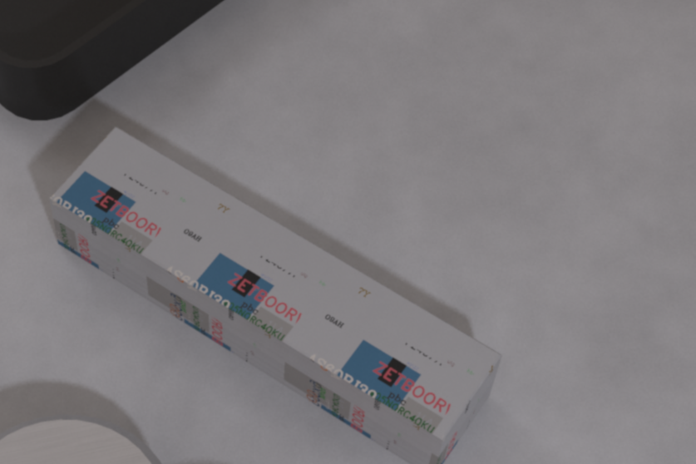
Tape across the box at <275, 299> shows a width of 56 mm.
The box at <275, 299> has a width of 56 mm.
